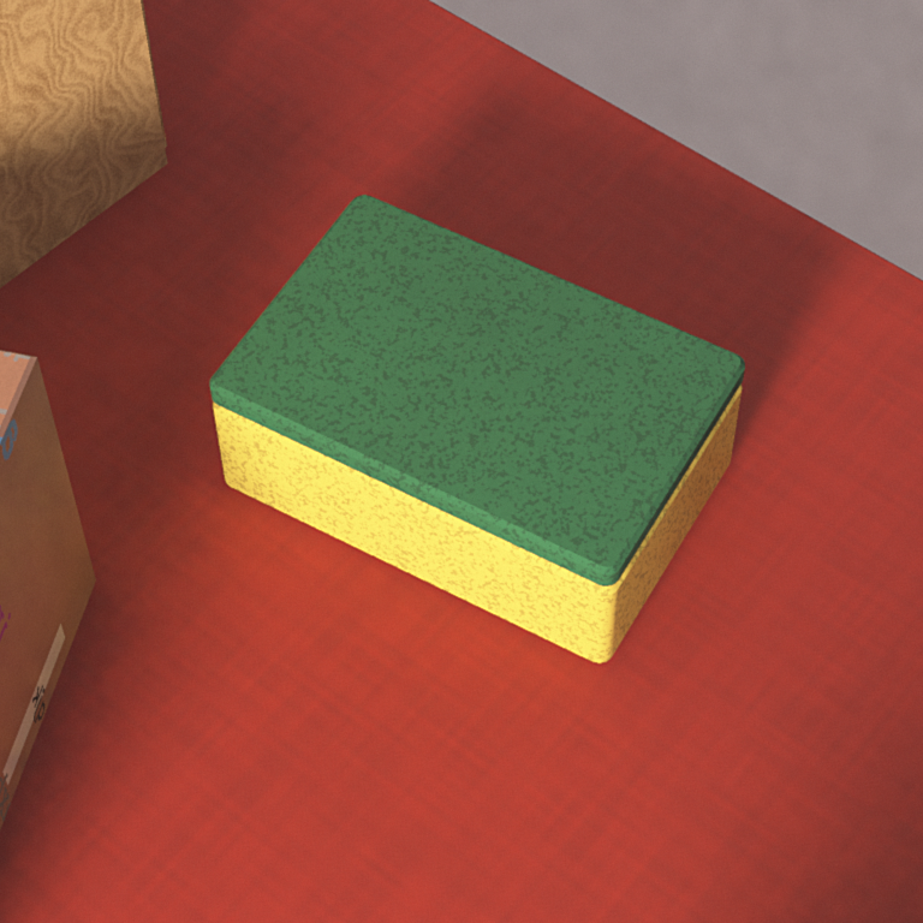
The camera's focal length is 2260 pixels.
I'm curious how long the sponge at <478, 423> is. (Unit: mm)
93 mm
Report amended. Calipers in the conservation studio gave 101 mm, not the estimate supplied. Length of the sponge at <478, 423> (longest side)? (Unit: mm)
101 mm
